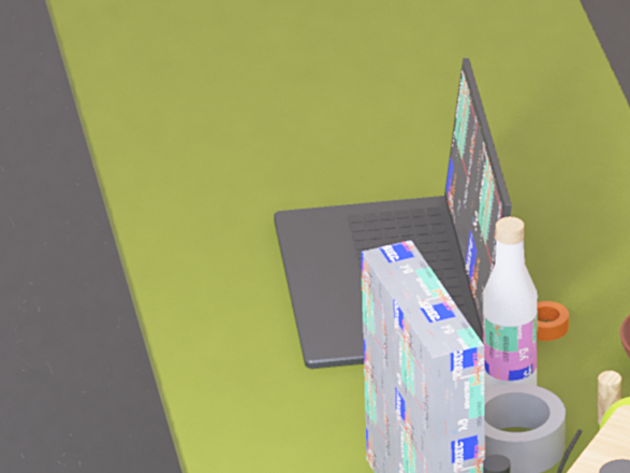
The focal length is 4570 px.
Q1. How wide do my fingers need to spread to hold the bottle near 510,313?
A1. Approx. 6 cm.

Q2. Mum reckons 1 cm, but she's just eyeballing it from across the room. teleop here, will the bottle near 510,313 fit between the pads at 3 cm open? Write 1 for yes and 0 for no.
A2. 0

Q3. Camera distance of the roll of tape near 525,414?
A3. Approx. 513 cm.

